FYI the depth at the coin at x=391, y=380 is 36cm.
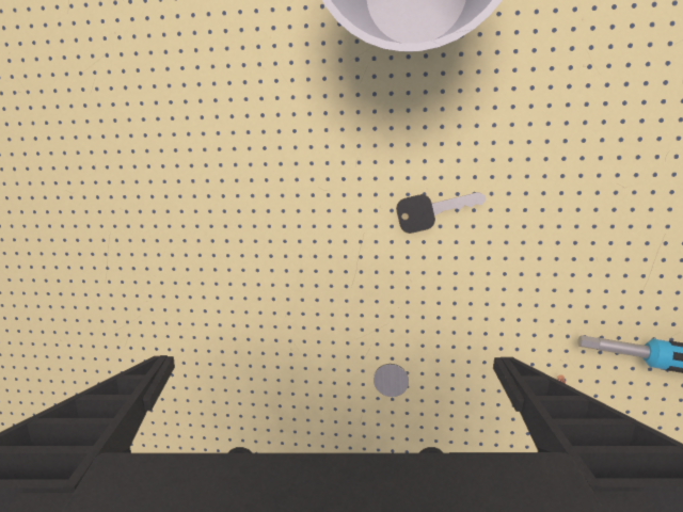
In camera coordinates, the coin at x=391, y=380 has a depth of 36cm.
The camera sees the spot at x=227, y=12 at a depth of 32.2cm.
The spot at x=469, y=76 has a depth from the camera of 30.8cm.
